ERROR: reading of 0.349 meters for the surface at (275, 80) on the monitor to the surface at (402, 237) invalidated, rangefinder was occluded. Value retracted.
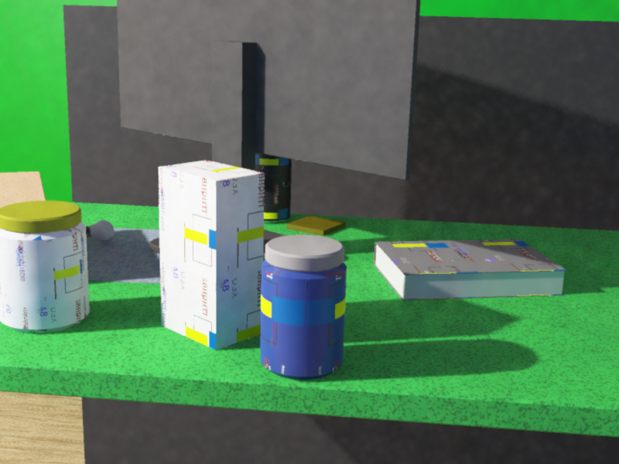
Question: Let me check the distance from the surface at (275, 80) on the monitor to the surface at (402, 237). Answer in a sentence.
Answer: It's about 0.339 meters.

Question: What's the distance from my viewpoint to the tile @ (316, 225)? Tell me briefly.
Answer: About 1.241 meters from the camera.

